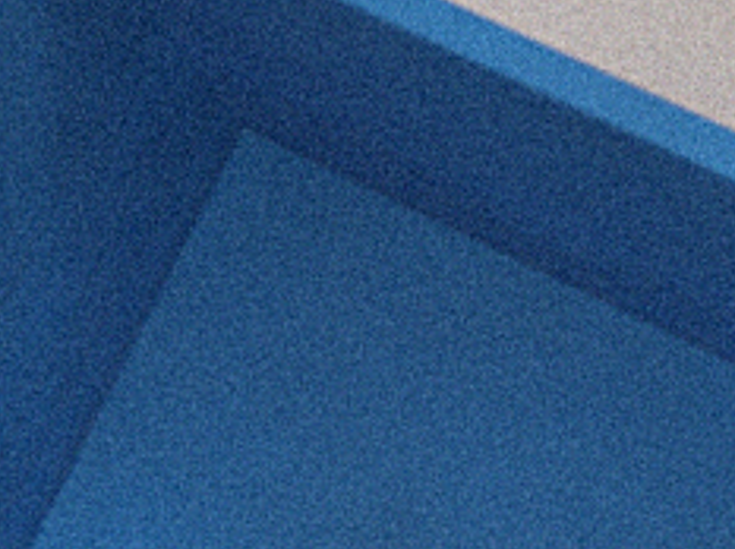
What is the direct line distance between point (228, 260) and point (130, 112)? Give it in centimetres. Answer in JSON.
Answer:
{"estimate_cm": 4.4}
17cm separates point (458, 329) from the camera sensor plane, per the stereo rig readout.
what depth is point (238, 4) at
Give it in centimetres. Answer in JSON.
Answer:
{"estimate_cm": 11}
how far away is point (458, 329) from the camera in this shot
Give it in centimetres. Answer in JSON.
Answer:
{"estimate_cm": 17}
